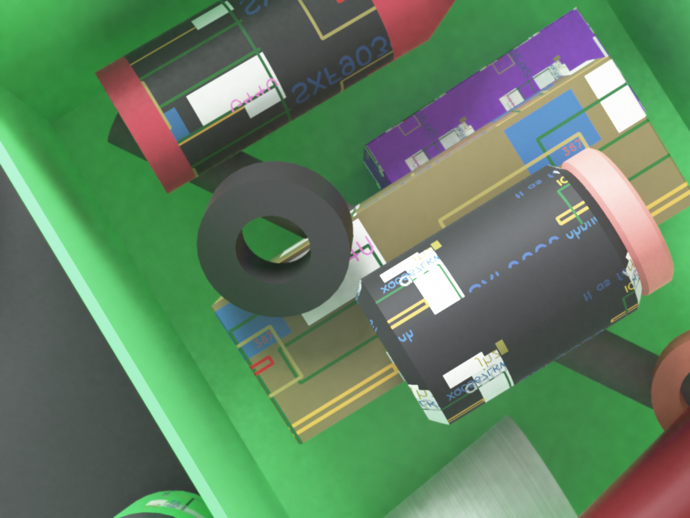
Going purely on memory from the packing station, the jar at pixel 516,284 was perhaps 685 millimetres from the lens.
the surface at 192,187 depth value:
768 millimetres
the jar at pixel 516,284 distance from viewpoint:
554 millimetres
